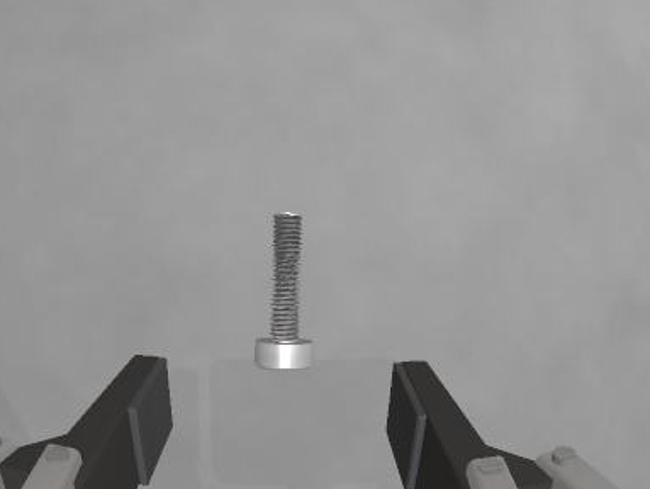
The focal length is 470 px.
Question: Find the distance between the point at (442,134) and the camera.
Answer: approximately 17.5 cm

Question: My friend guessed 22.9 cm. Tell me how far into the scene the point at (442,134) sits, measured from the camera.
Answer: approximately 17.5 cm

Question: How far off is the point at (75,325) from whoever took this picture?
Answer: approximately 15.1 cm

